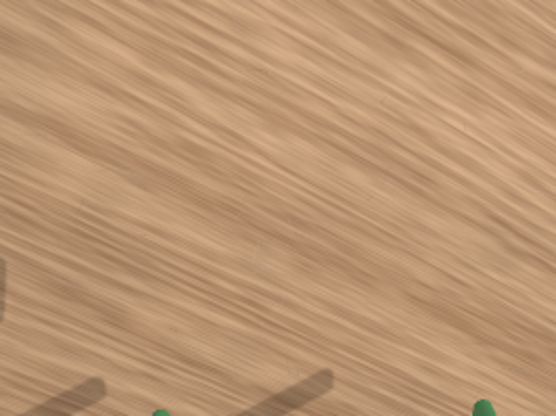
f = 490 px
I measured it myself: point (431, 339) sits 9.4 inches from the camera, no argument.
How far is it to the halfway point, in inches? 4.7 inches.
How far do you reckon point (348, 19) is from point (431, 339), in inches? Roughly 6.1 inches.
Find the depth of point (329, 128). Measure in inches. Roughly 8.6 inches.
